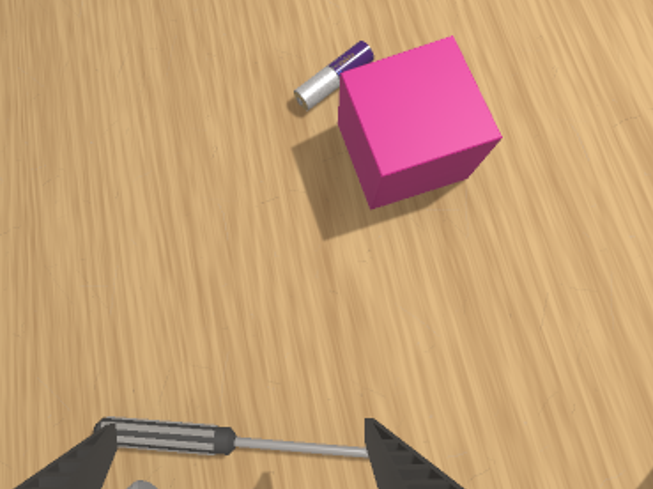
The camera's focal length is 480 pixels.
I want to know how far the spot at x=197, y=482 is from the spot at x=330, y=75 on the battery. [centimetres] About 23.2 cm.
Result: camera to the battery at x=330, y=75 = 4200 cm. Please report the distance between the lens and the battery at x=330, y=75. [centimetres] I think there's been a mix-up: it looks like 27.7 cm, not 4200 cm.
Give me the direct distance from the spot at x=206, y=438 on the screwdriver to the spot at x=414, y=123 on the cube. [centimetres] About 18.2 cm.
